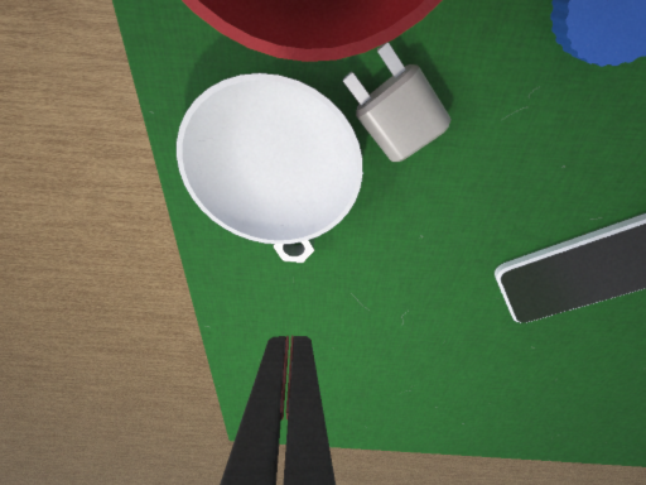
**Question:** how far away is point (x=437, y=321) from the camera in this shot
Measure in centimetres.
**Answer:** approx. 32.5 cm

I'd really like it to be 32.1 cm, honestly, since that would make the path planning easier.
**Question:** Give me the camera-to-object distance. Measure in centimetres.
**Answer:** approx. 32.5 cm

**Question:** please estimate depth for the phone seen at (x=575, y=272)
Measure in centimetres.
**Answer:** approx. 27 cm

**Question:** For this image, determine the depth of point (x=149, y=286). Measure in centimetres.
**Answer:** approx. 150.5 cm

